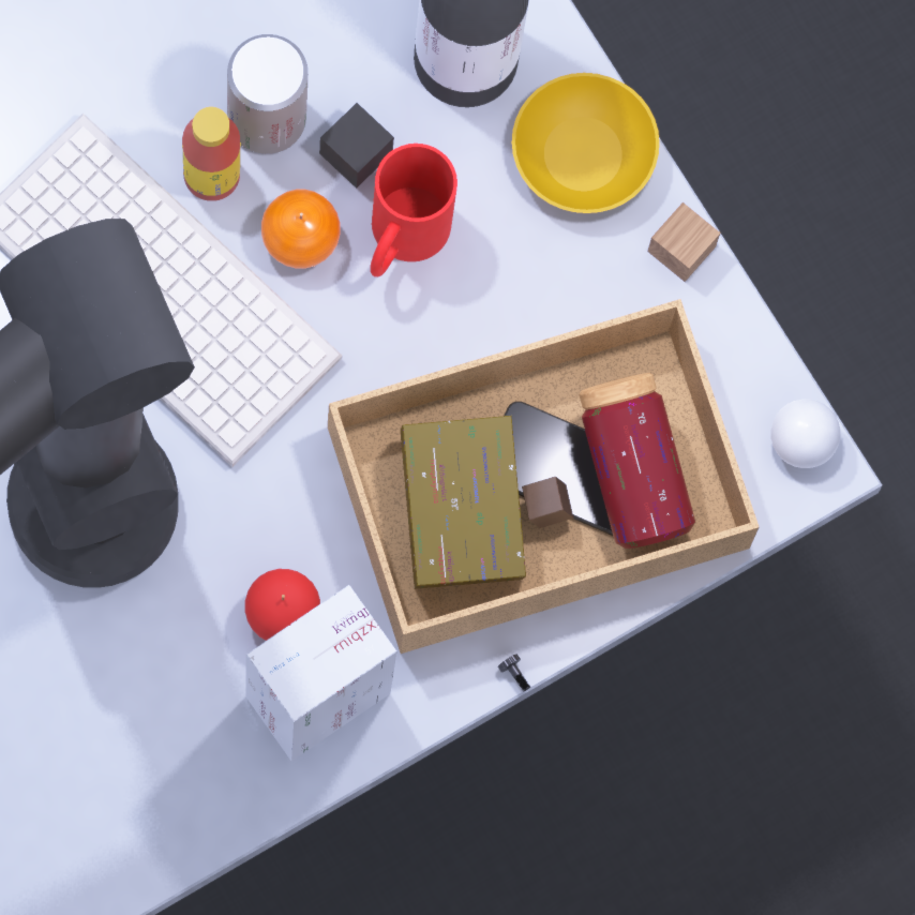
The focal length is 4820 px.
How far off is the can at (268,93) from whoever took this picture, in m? 3.91
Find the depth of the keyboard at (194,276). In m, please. 3.98
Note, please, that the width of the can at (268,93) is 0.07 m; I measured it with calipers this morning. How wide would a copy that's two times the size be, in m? 0.14
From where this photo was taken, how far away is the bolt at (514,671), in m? 4.24
